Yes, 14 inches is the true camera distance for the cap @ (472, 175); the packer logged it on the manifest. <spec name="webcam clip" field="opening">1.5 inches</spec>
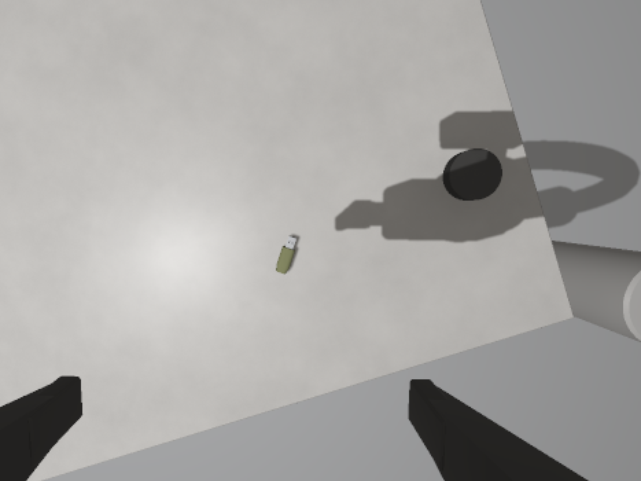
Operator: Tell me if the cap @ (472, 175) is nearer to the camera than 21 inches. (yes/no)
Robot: yes
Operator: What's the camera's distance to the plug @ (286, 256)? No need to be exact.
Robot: roughly 14 inches
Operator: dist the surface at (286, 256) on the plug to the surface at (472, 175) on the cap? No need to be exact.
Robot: roughly 8 inches
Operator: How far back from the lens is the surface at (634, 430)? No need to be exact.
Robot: roughly 49 inches
